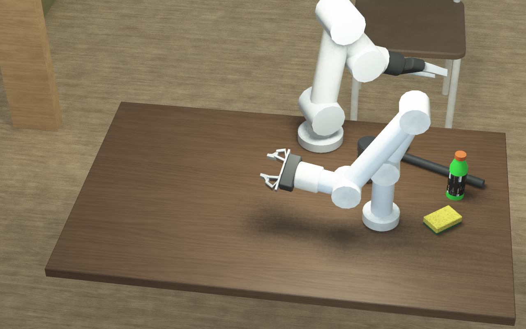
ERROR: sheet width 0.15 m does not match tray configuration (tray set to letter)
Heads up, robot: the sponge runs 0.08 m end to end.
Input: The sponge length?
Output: 0.08 m
